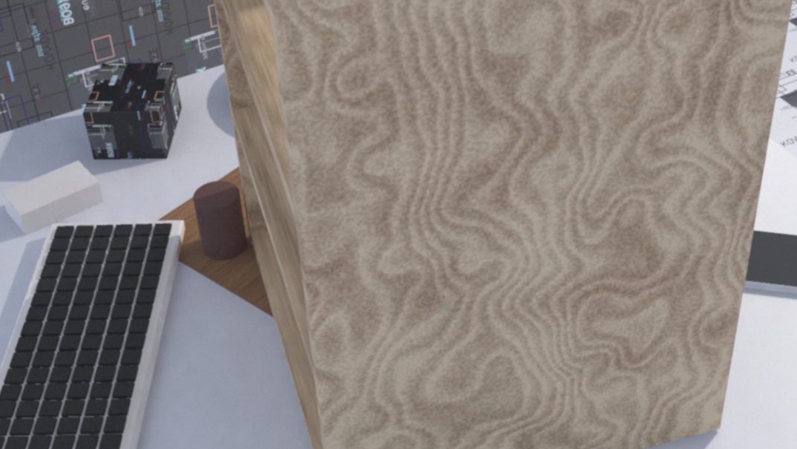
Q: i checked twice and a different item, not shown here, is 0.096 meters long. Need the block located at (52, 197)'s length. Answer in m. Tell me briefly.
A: I make the block located at (52, 197) about 0.088 meters.
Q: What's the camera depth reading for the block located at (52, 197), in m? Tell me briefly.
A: Somewhere near 1.261 meters.
